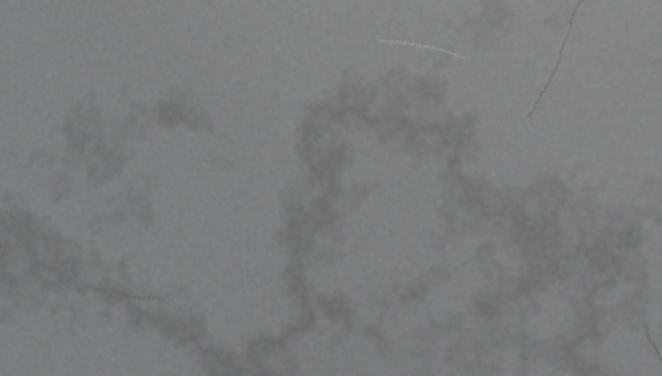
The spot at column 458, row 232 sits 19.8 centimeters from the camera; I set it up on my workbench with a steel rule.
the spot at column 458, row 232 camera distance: 19.8 centimeters.
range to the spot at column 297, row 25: 19.1 centimeters.
